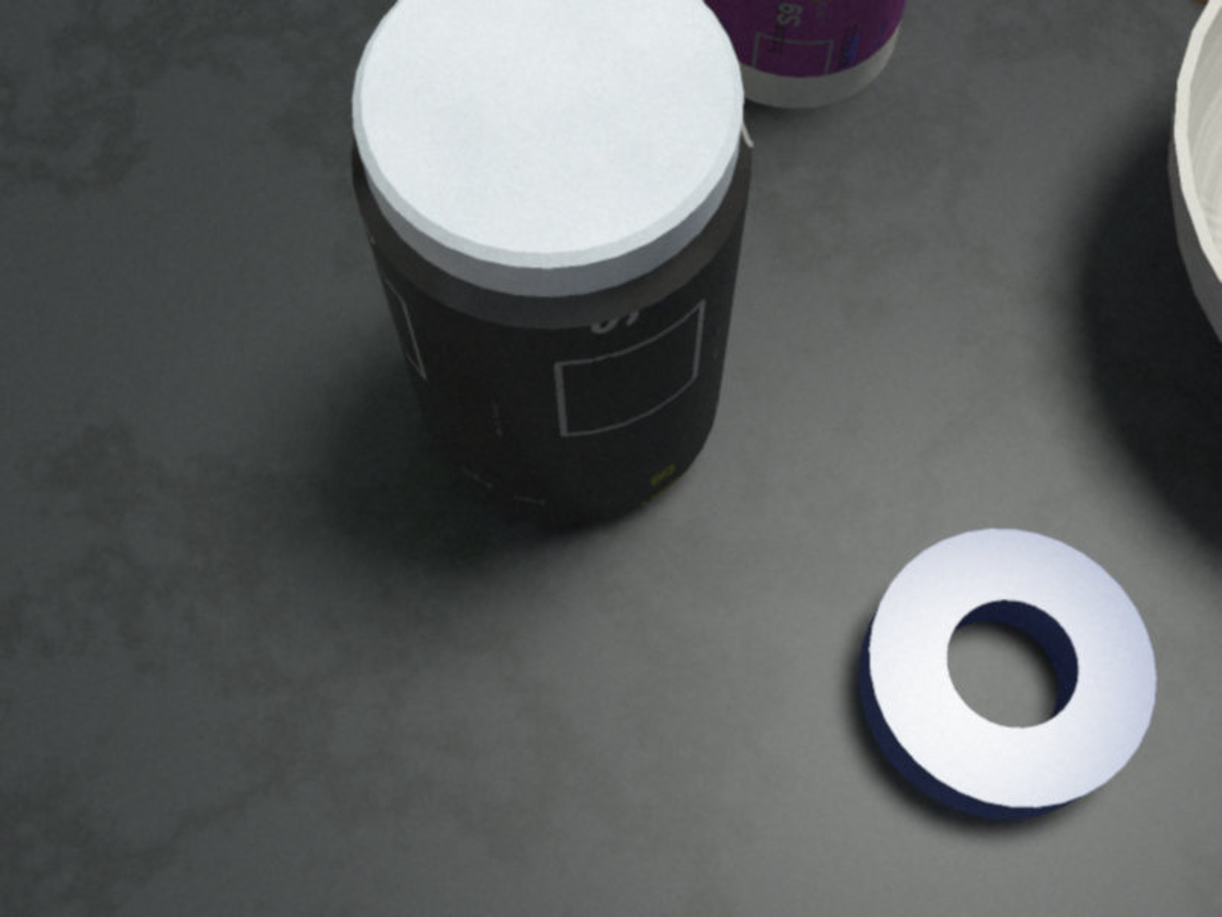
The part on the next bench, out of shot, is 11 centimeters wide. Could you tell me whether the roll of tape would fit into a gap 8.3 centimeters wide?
yes
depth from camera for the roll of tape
around 36.8 centimeters
